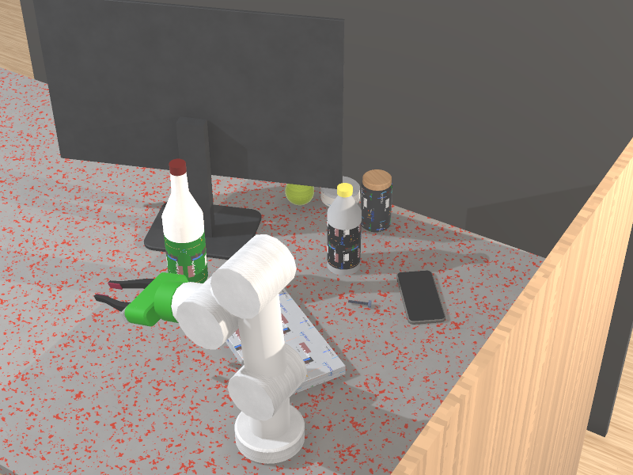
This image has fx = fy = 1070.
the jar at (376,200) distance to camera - 218 centimeters
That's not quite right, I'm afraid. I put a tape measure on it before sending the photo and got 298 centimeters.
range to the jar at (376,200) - 298 centimeters
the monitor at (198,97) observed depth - 279 centimeters
